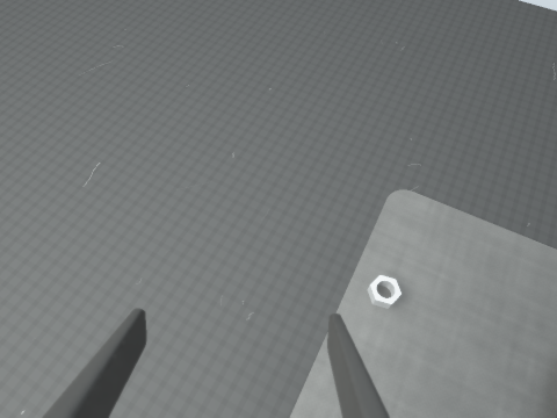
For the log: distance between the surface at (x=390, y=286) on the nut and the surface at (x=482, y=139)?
148 millimeters
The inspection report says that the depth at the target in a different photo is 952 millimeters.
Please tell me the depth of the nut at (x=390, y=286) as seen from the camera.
248 millimeters
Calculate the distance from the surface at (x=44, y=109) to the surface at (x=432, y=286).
313 millimeters
